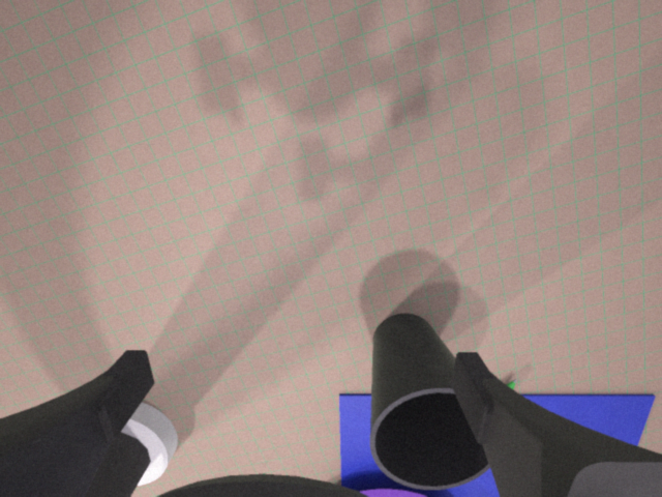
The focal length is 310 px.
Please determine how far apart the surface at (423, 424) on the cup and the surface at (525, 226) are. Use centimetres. 17.1
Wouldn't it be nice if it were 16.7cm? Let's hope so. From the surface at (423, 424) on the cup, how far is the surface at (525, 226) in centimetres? 17.1
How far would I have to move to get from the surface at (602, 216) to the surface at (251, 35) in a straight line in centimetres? 29
